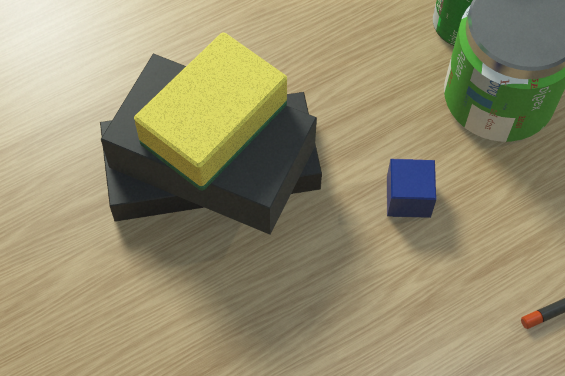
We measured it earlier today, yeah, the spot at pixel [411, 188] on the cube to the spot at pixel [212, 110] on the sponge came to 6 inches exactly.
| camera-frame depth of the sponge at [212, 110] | 26 inches. |
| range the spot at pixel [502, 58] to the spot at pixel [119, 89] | 11 inches. |
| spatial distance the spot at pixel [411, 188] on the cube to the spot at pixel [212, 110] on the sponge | 6 inches. |
